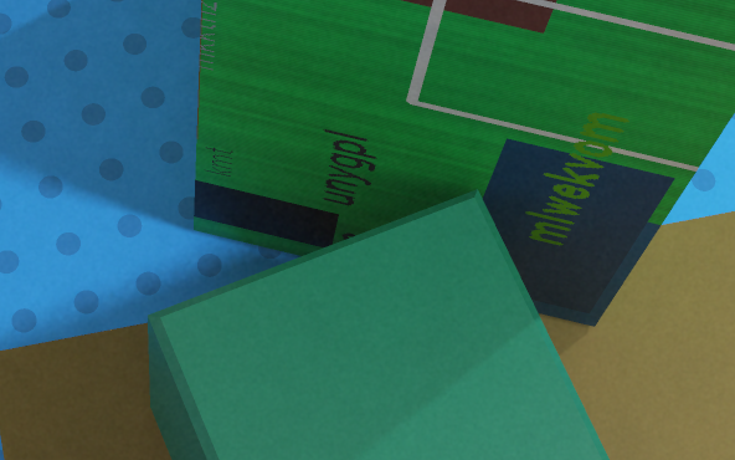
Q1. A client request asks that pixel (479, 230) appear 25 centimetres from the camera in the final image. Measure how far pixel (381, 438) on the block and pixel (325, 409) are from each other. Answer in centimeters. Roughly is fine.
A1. Looks like 1 centimetre.

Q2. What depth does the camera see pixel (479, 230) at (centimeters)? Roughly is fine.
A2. 29 centimetres, roughly.

